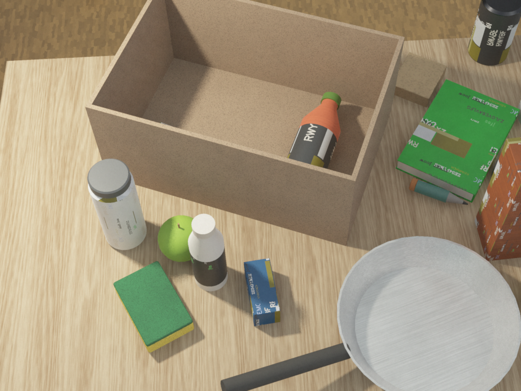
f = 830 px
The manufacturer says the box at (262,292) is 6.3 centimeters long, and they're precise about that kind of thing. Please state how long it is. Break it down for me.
Real span = 6.3 cm (your figure)
Answer: 6.3 cm
